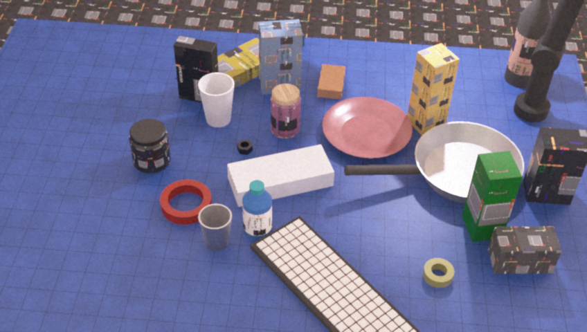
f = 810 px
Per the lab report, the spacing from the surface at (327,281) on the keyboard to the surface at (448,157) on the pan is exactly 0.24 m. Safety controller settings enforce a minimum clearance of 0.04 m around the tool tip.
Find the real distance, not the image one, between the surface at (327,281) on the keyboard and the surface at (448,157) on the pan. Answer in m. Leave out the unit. 0.24
